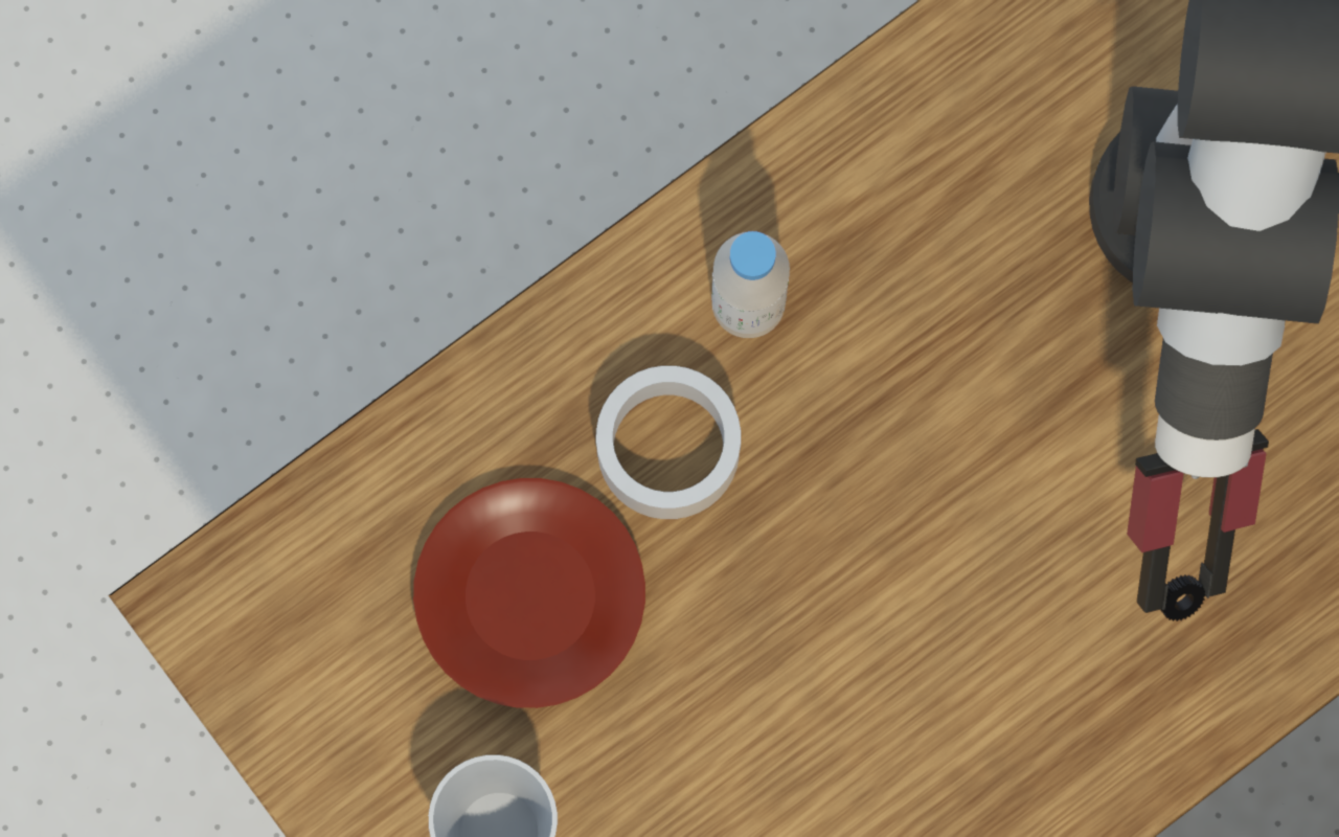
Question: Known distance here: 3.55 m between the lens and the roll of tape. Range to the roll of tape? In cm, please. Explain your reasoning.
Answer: Distance from the camera ~ 355.0 cm (your figure)
So the depth is 355.0 cm.
